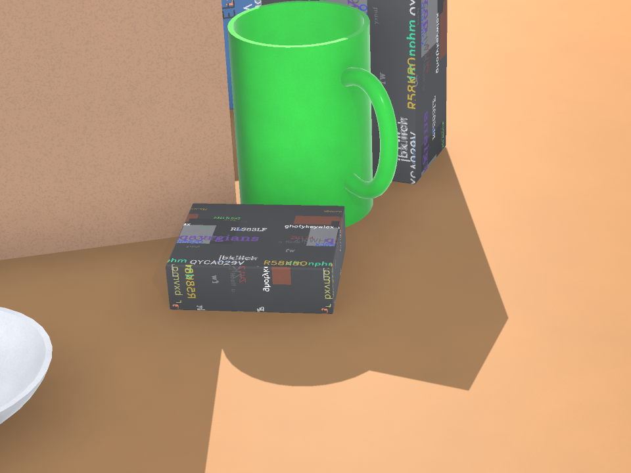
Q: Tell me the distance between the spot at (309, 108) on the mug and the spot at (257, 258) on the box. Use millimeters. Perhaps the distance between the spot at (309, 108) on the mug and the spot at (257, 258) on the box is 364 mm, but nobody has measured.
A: 96
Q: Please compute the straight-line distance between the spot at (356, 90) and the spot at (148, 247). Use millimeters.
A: 148
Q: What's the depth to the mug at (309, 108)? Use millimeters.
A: 718
